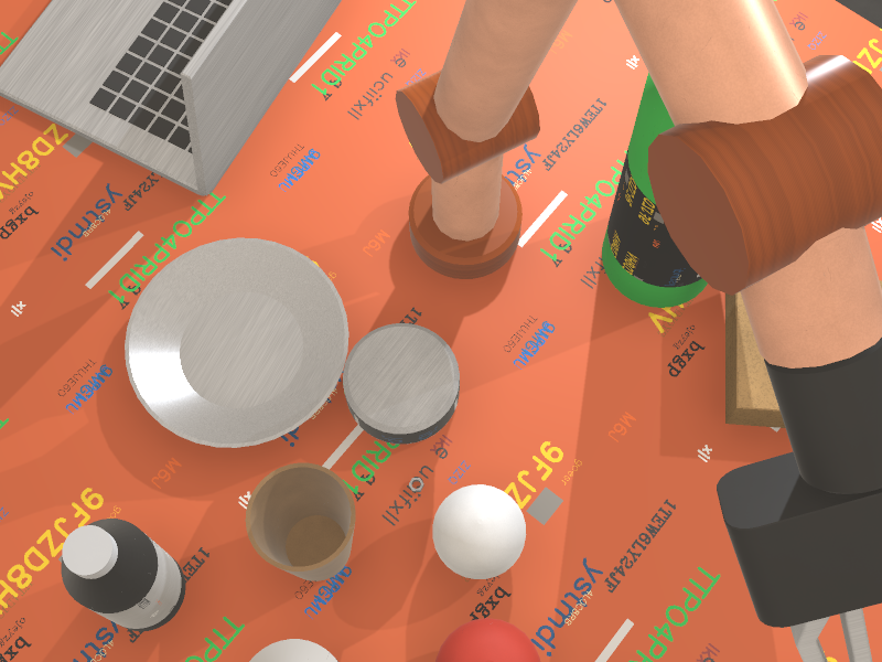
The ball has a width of 63 mm.
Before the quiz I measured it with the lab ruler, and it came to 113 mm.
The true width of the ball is 113 mm.
